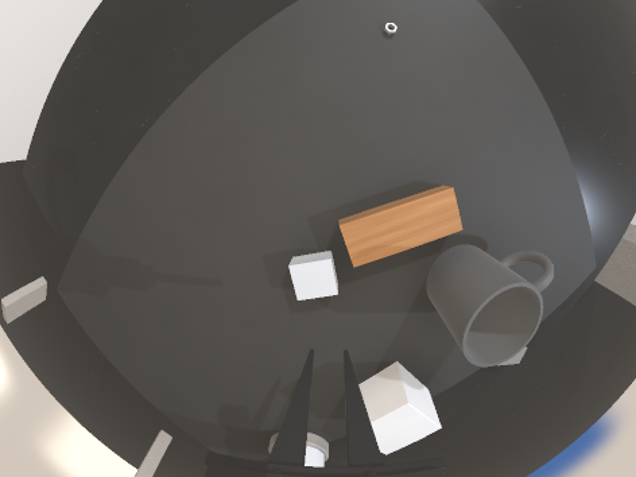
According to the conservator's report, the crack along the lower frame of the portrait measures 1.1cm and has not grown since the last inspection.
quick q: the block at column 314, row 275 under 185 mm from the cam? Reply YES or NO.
NO
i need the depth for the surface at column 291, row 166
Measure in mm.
217
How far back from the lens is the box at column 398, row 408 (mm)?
206
